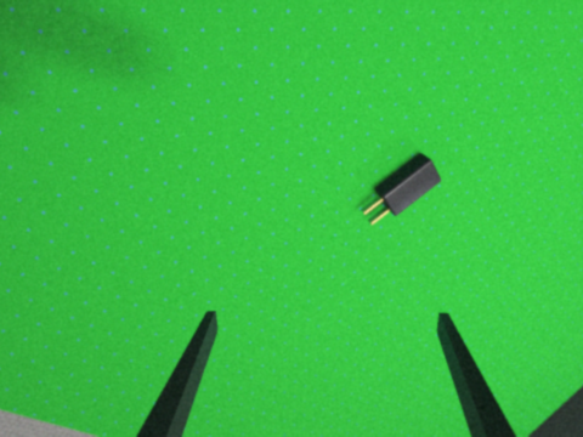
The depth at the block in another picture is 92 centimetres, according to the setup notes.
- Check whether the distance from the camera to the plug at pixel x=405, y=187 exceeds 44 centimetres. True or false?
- False
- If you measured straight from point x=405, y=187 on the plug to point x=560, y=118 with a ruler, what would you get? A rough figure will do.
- 17 centimetres
